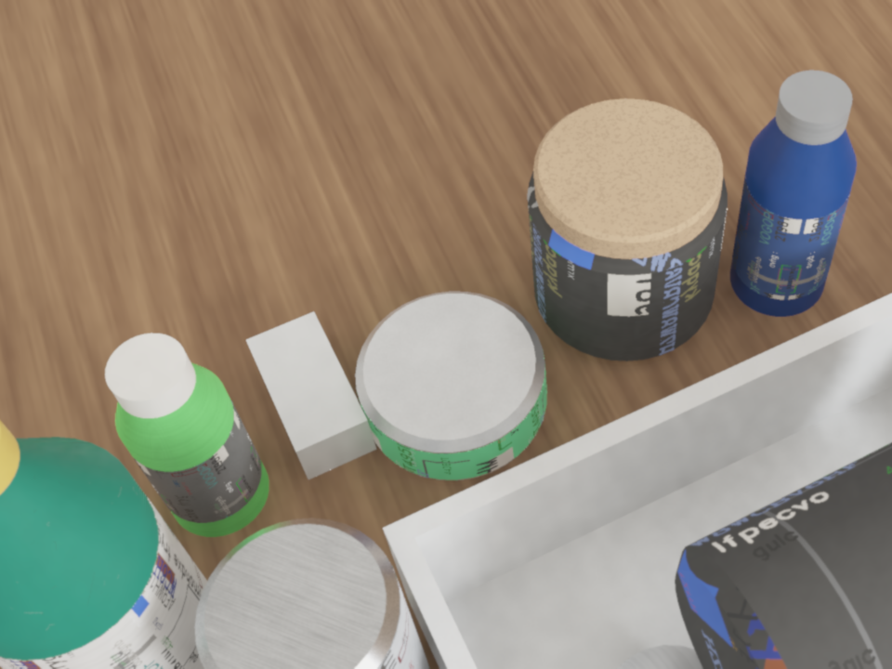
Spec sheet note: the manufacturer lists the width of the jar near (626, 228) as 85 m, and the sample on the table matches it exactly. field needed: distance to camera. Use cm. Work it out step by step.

85 m can't be right, so I'll go by the picture.
True size ≈ 8.5 cm
Opposite edges: (531, 237), (723, 222)
Size in pixels = √((723 - 531)² + (237 - 222)²) = 193 px
Focal length ≈ 1210 px
Distance = focal length · true size / size in pixels = 1210 · 8.5 / 193 = 53.3 cm
